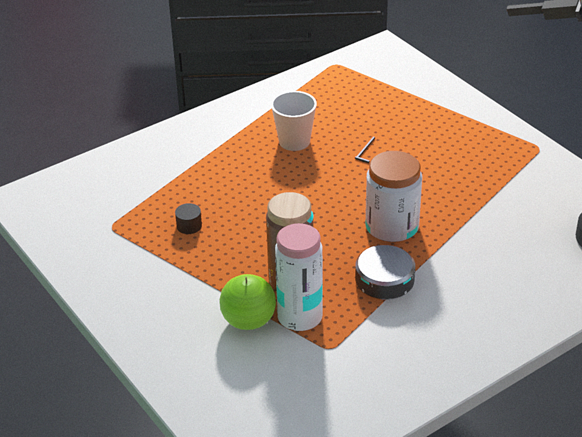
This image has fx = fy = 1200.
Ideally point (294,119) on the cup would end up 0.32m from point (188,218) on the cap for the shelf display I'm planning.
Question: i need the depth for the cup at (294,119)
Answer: The cup at (294,119) sits 1.92m from the camera.

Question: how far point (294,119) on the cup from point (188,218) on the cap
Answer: As the crow flies, point (294,119) on the cup to point (188,218) on the cap is 0.25m.

